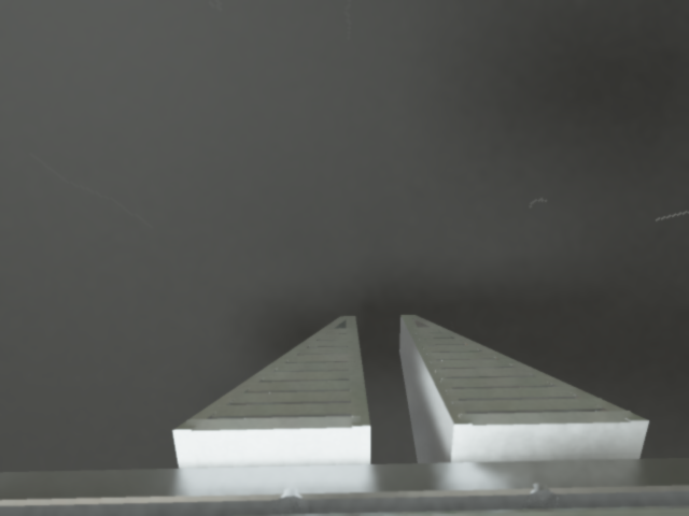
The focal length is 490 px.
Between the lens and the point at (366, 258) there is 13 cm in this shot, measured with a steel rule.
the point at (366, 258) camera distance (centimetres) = 13
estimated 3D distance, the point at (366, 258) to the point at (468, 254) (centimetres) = 3
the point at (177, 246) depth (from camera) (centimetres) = 12
